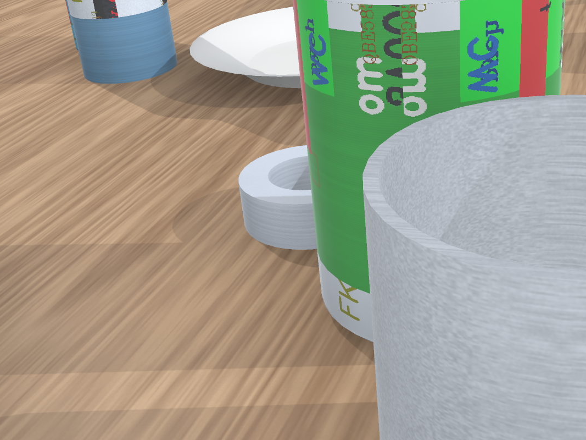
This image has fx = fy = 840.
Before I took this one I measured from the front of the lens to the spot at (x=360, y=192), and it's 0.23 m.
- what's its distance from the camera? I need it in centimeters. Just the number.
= 23
